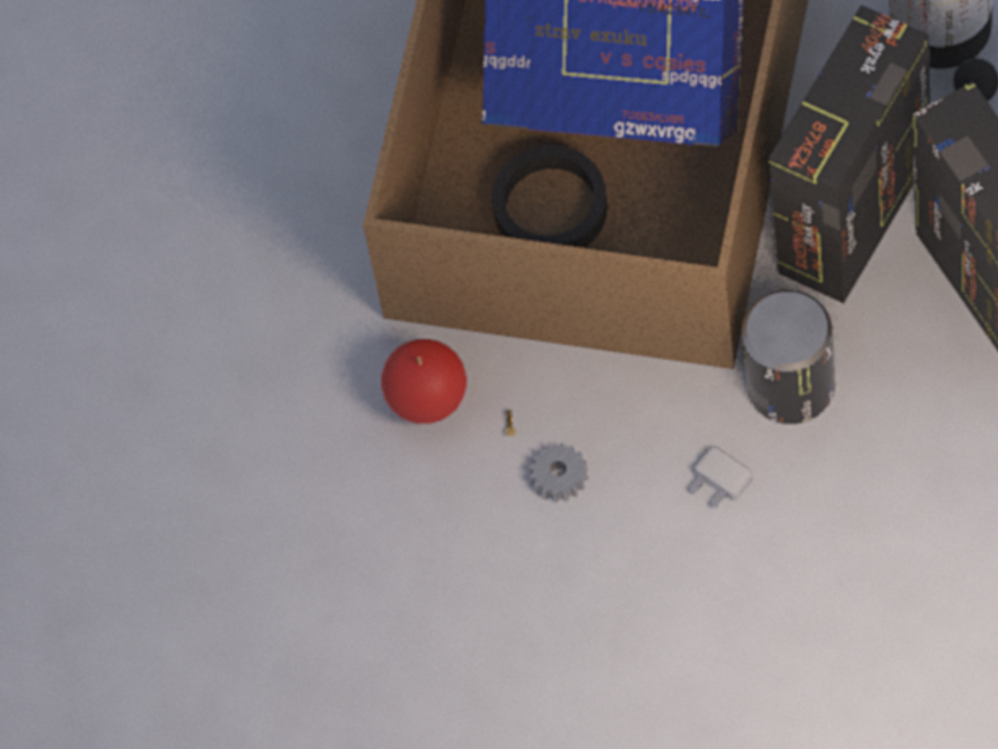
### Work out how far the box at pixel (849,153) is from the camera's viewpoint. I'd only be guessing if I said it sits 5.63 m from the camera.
Depth: 4.45 m.

